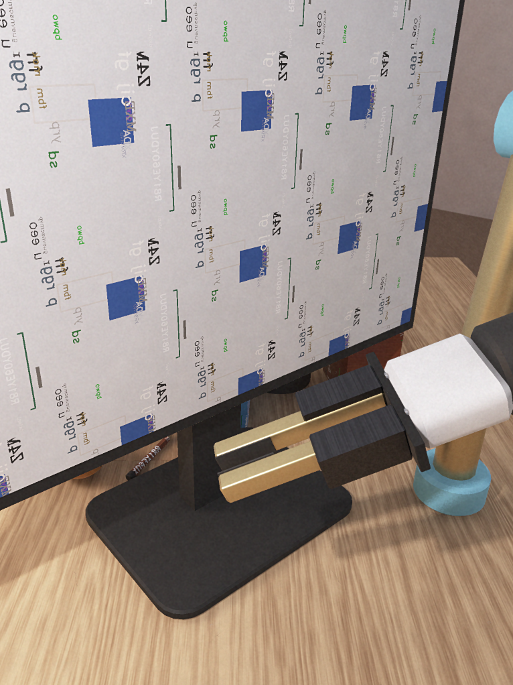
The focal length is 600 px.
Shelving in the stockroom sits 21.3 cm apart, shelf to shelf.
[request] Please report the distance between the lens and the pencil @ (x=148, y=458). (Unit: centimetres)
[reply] 64.3 cm.
